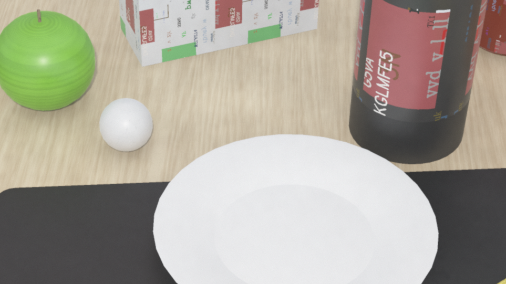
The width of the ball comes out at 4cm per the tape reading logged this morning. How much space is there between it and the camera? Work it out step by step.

Real span ≈ 4.0 cm (your figure)
Edge pixels: (107, 143), (144, 106)
Apparent span = √((144 - 107)² + (143 - 106)²) = 52 px
Focal length ≈ 1190 px
Distance from the camera = focal length × real span / apparent span = 1190 × 4.0 / 52 = 91.5 cm
